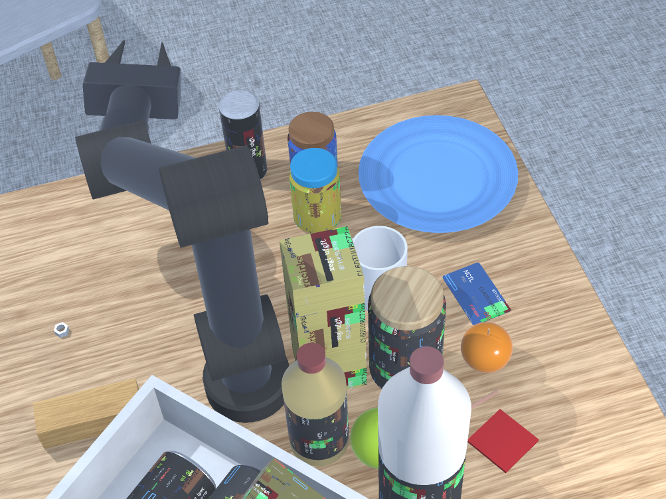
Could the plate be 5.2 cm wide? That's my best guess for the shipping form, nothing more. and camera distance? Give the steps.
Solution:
Physical size ≈ 21.5 cm
Opposite edges: (358, 174), (517, 174)
Size in the image = 517 − 358 = 159 px
Focal length ≈ 1110 px
Distance = focal length × physical size / size in the image = 1110 × 21.5 / 159 = 150.1 cm
